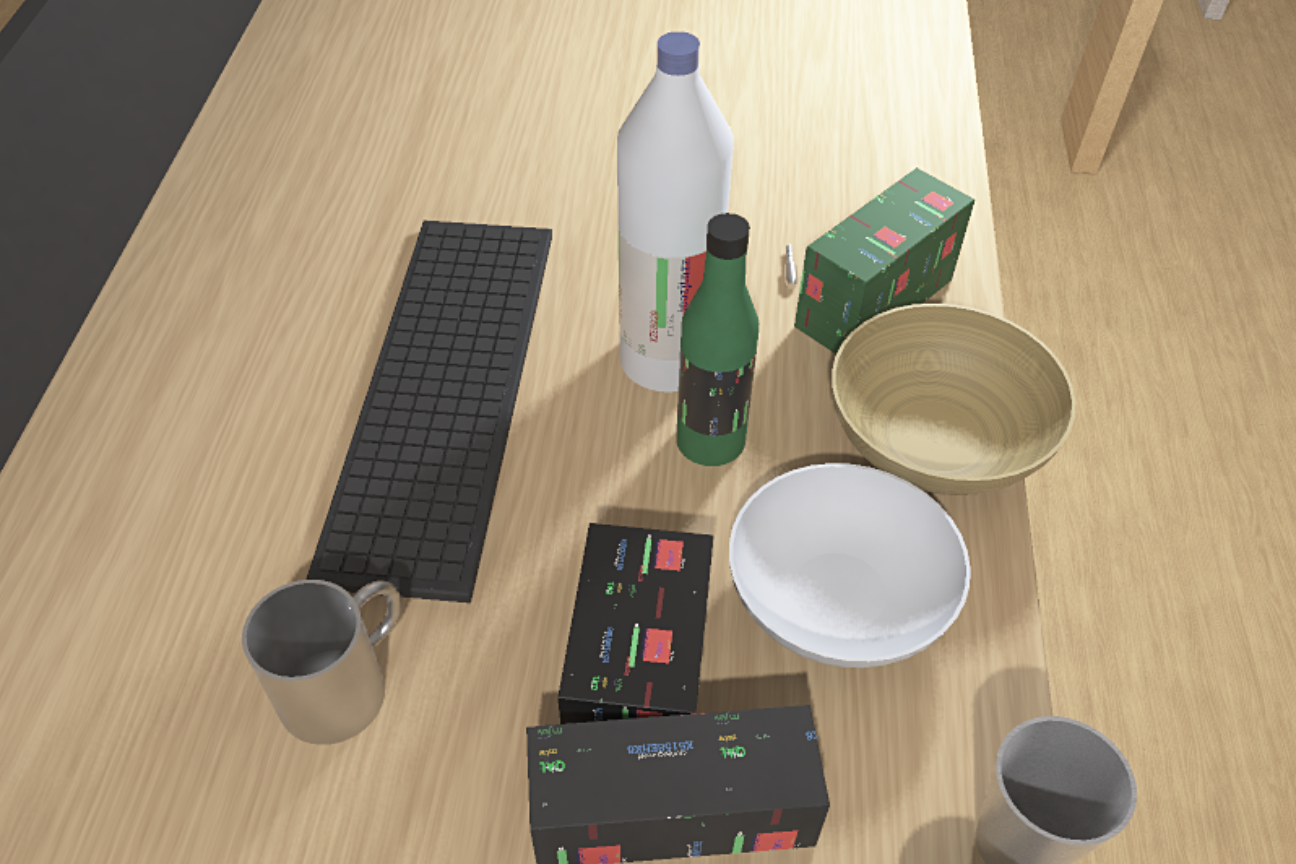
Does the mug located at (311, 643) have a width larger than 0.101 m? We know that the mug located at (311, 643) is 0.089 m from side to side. no
